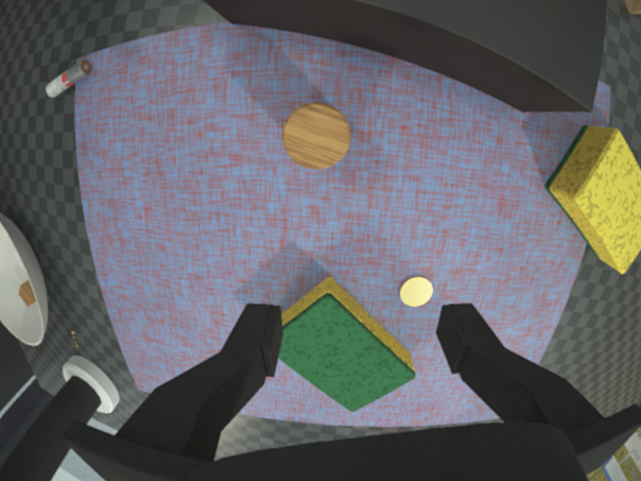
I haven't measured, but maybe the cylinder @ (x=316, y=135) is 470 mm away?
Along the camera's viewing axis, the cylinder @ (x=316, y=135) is 139 mm out.
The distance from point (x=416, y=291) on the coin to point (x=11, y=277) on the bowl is 483 mm.
